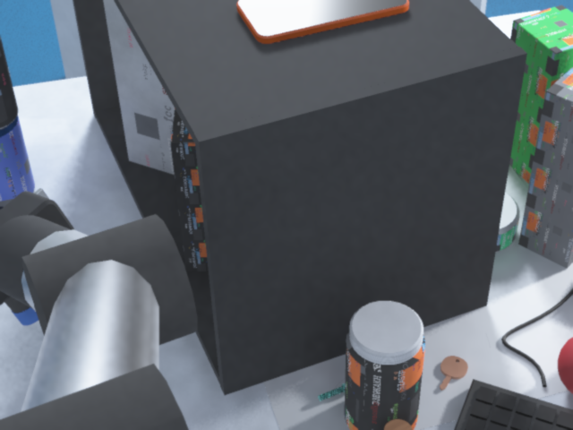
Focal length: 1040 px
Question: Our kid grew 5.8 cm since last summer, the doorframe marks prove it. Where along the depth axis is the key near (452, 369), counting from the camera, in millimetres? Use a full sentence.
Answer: In camera coordinates, the key near (452, 369) has a depth of 1019 mm.

